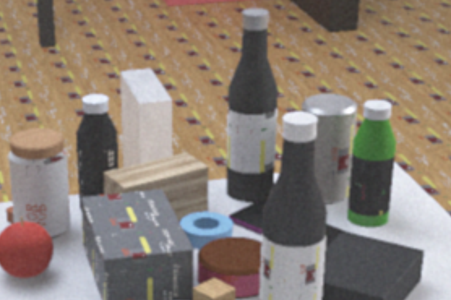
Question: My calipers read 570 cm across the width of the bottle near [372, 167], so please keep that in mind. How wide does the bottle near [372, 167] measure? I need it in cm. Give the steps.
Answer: 570 cm can't be right, so I'll go by the picture.
Distance ≈ 128.5 cm
Opposite edges: (352, 162), (393, 165)
Apparent span = √((393 − 352)² + (165 − 162)²) = 41 px
Focal length ≈ 1110 px
Actual span = distance × apparent span ÷ focal length = 128.5 × 41 ÷ 1110 = 4.7 cm
